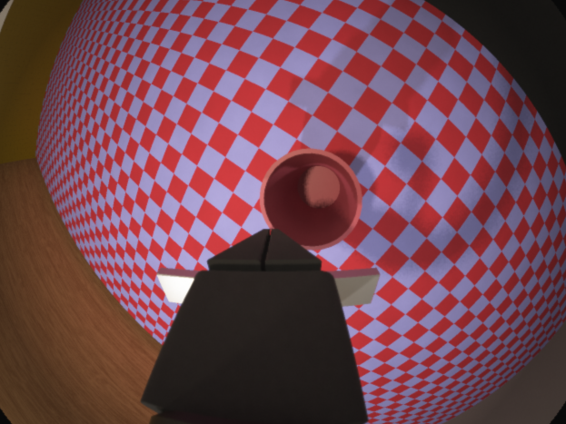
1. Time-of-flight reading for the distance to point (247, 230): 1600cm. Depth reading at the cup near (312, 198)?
Roughly 21cm.
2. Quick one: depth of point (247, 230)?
1600cm can't be right. It looks like about 24.1cm.
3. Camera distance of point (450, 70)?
It's roughly 14.1cm from the lens.
